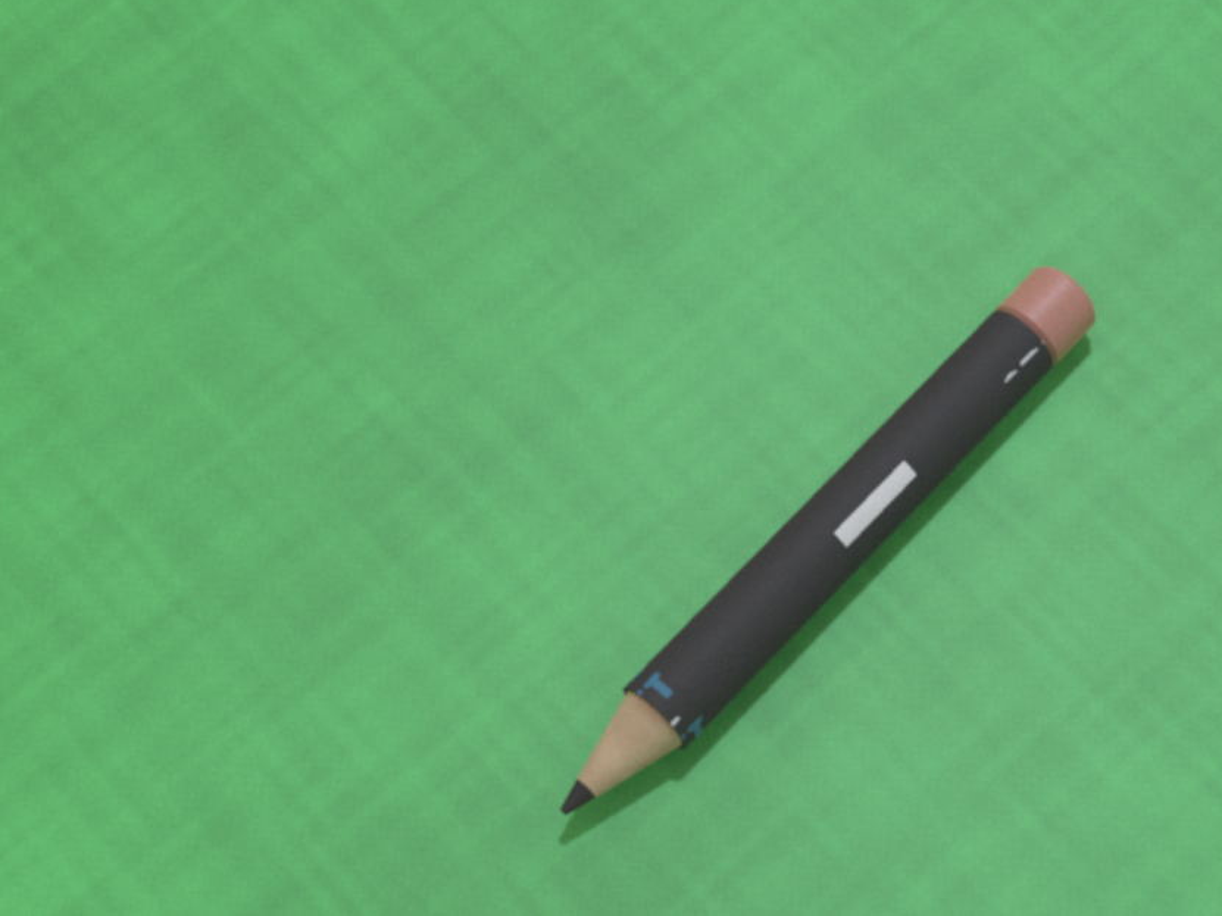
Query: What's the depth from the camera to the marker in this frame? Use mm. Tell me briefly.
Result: Approximately 398 mm.
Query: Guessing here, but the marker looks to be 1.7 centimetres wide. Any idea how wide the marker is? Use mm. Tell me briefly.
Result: Probably around 12 mm.
